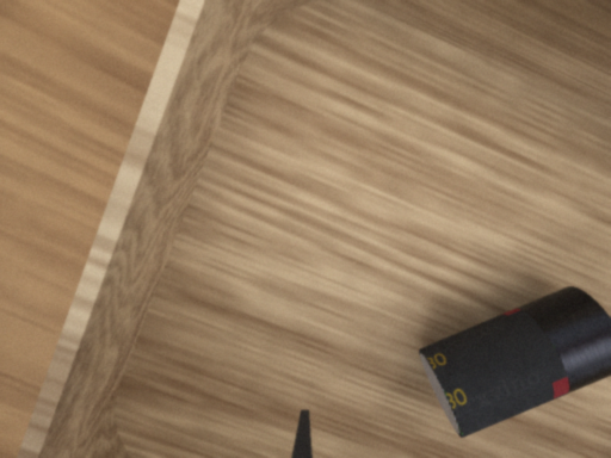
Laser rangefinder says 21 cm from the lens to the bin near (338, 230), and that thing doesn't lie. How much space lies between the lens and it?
21 cm from the camera.
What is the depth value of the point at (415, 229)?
21.2 cm from the camera.
